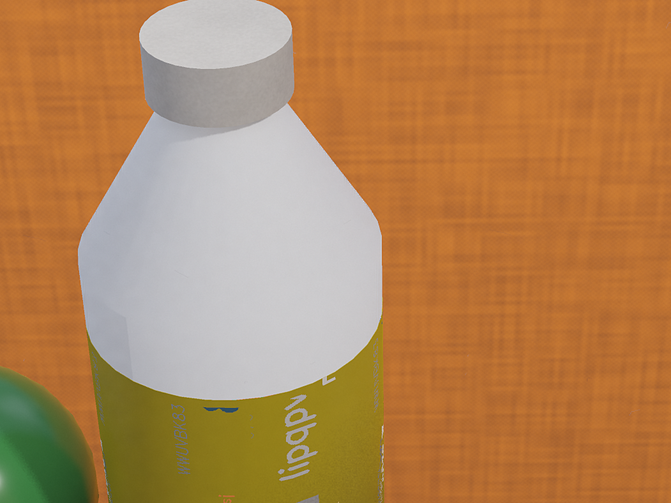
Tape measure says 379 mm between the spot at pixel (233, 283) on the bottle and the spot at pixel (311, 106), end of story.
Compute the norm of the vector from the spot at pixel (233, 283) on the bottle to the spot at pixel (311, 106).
379 mm.

